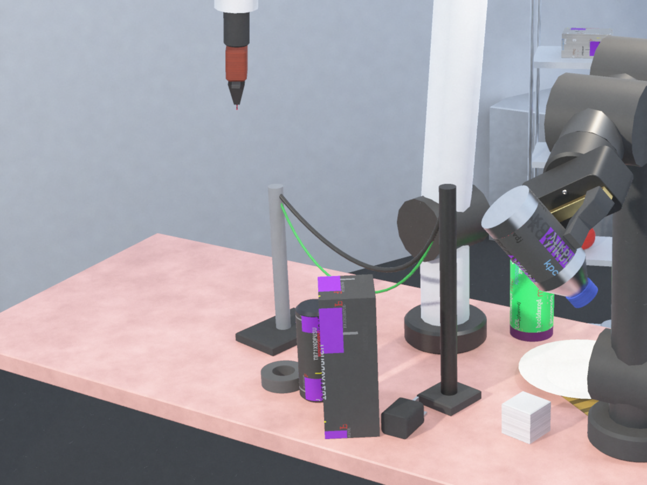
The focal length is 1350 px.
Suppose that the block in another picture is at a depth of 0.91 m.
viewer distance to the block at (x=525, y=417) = 1.68 m
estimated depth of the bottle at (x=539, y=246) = 1.3 m
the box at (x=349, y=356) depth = 1.68 m
